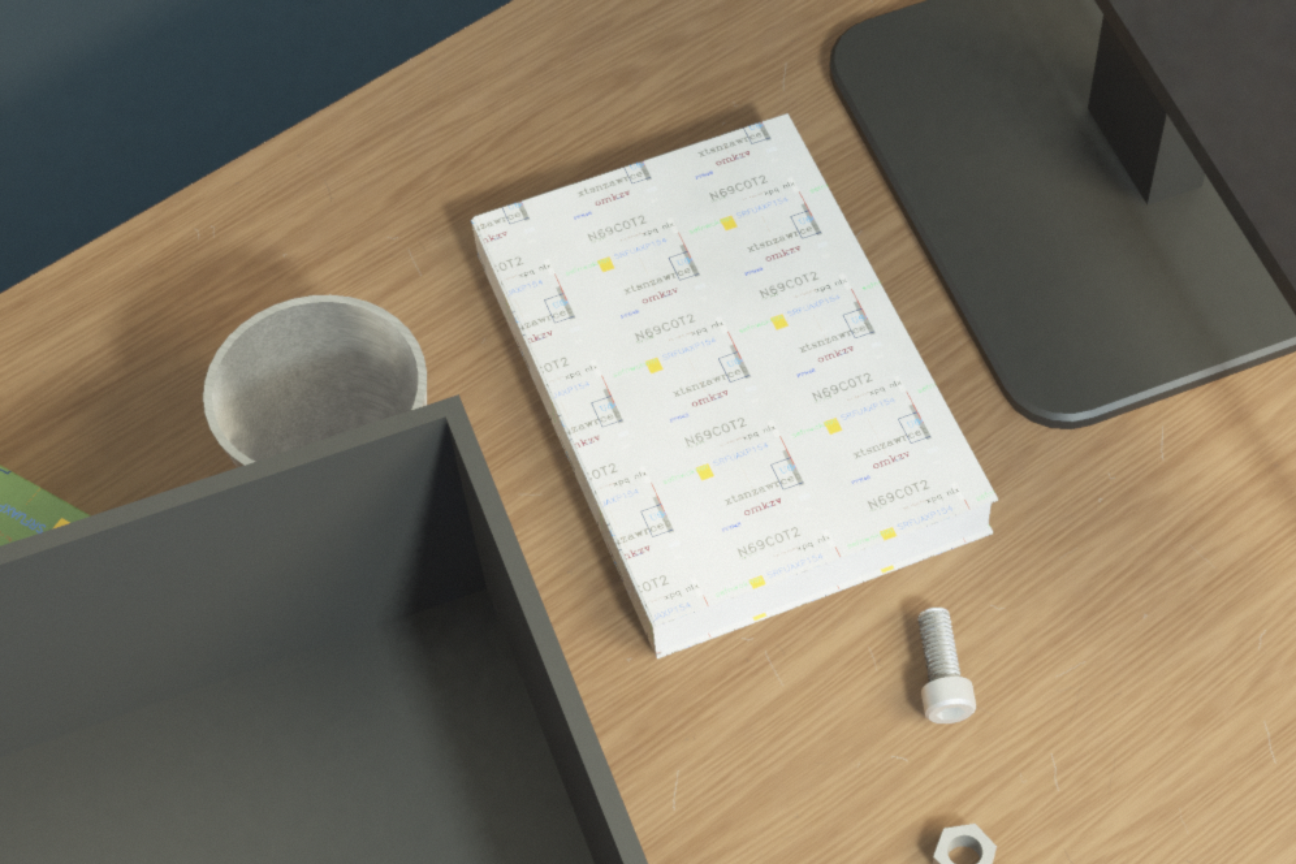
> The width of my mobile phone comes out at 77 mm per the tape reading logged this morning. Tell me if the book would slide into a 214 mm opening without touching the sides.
Yes.
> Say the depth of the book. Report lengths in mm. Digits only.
882
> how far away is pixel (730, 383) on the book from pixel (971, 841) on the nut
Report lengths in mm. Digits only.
200
